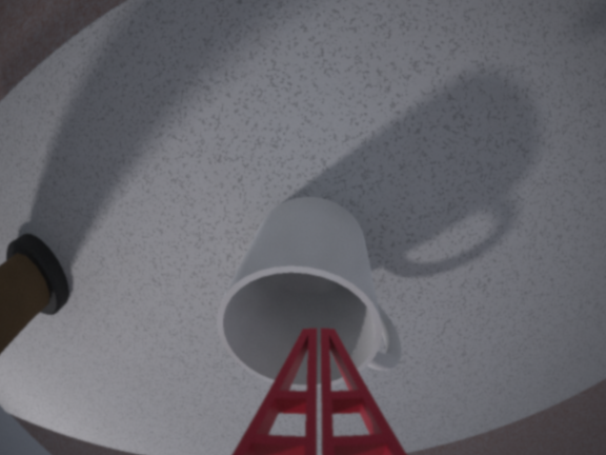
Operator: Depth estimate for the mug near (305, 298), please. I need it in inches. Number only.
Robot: 9
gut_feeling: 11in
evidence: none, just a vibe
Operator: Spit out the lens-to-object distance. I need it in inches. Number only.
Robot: 9
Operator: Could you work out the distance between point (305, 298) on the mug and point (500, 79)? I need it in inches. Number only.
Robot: 8
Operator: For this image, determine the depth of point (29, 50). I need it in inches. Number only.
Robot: 30.9
